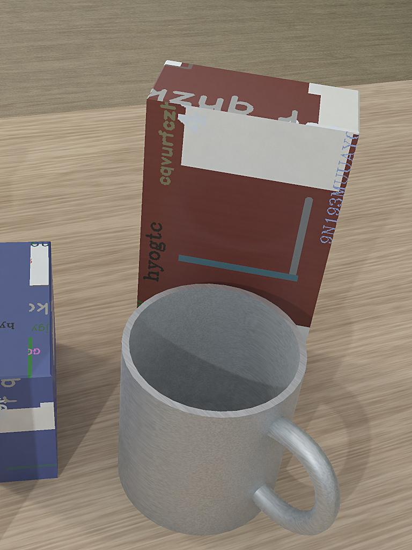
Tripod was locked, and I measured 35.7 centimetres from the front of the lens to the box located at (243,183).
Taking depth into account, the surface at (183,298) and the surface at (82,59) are 239.4 centimetres apart.
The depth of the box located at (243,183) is 35.7 centimetres.
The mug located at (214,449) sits 32.5 centimetres from the camera.
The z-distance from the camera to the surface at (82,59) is 260.1 centimetres.
